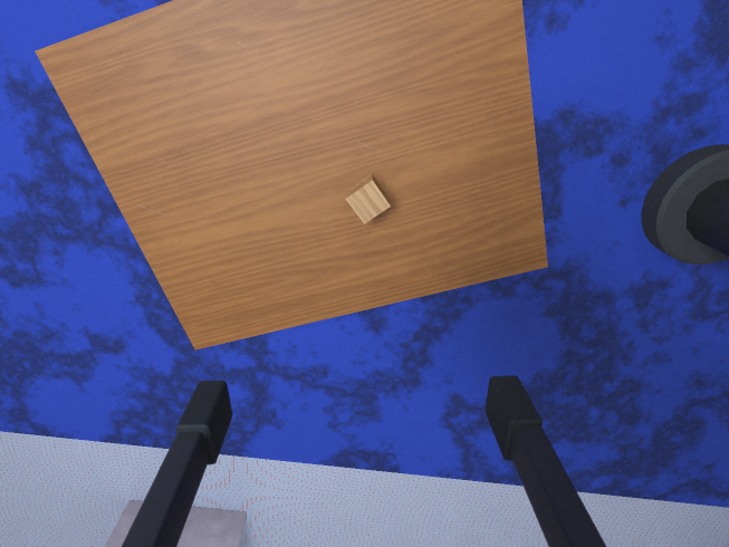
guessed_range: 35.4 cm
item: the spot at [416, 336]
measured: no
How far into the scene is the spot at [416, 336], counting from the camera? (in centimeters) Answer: The camera is separated from the spot at [416, 336] by 39.8cm.
